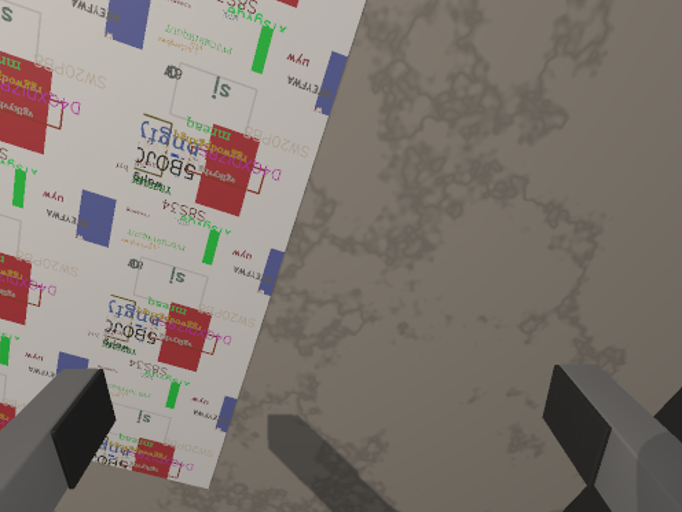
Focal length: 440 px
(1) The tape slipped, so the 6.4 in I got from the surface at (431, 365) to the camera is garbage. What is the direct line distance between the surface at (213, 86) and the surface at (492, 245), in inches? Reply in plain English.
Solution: They're about 3.9 in apart.
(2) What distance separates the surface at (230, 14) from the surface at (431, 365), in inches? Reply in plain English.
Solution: approx 5 in
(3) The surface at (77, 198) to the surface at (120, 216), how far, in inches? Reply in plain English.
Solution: They're about 0.5 in apart.
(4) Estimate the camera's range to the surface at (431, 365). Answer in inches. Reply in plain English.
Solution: It's 6.3 in away.
